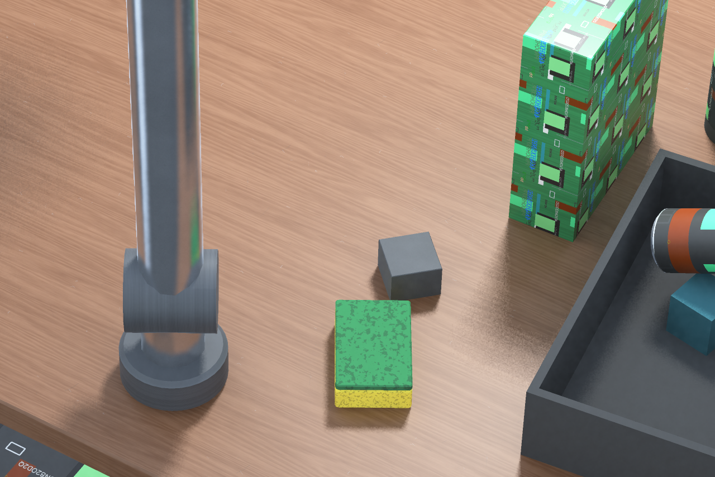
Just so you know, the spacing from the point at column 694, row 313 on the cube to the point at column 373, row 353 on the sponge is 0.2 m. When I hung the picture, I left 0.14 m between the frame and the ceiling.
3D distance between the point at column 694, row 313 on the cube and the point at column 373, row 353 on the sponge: 0.2 m.
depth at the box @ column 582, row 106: 1.84 m.
